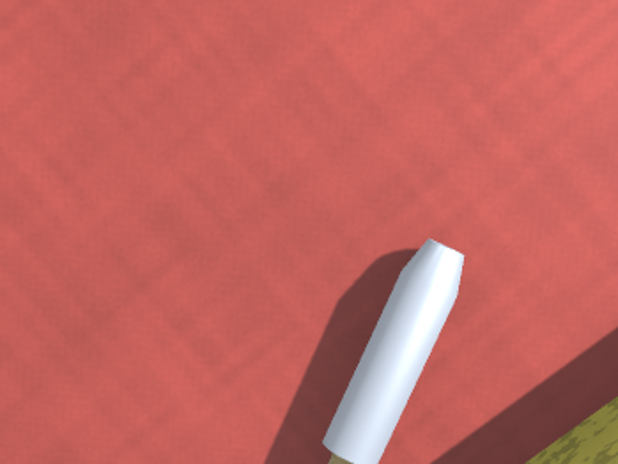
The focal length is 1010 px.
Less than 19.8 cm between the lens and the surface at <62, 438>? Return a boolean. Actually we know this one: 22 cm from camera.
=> false
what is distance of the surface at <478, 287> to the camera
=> 21.3 cm
